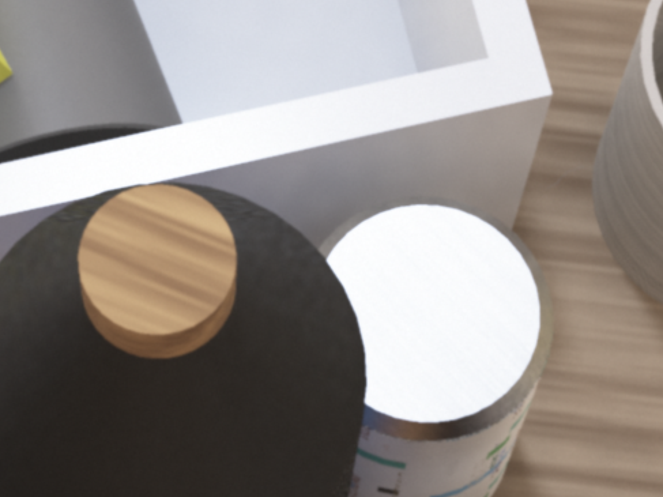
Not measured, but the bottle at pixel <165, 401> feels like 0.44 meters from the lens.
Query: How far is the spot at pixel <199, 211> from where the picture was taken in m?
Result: Around 0.565 meters.
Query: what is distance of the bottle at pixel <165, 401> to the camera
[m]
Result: I'd say 0.586 meters.
